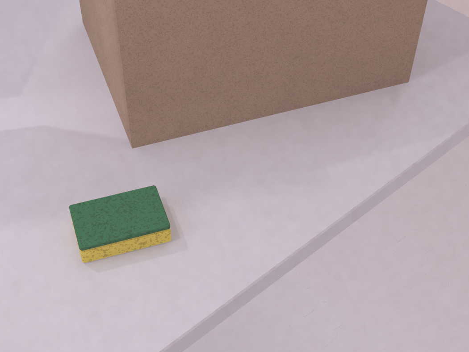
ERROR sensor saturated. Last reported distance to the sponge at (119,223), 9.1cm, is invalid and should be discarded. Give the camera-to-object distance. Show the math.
True size: about 10.2 cm
Opposite edges: (75, 234), (165, 212)
Size in the image = sqrt((165 - 75)^2 + (234 - 212)^2) = 93 px
Focal length: about 740 px
Depth = focal length * true size / size in the image = 740 * 10.2 / 93 = 81.2 cm
